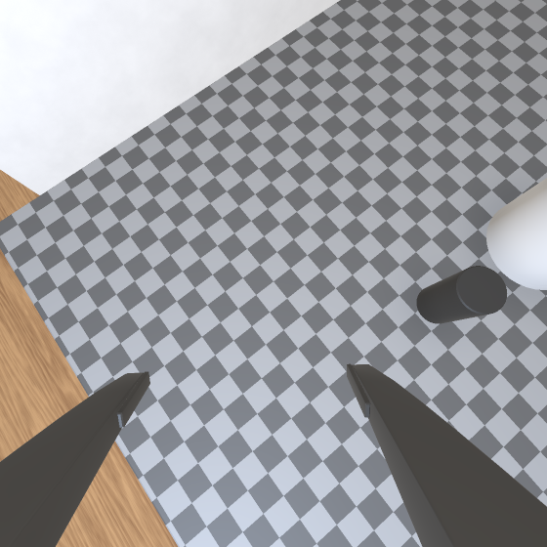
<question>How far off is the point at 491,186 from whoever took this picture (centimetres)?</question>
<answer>31 centimetres</answer>
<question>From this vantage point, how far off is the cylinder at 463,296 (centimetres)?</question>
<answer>21.7 centimetres</answer>
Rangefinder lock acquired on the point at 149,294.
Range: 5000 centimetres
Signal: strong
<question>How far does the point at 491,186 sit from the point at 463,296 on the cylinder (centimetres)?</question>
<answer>15.9 centimetres</answer>
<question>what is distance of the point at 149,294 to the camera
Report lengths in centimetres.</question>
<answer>It looks closer to 29.2 centimetres, so I'd double-check that 5000 centimetres.</answer>
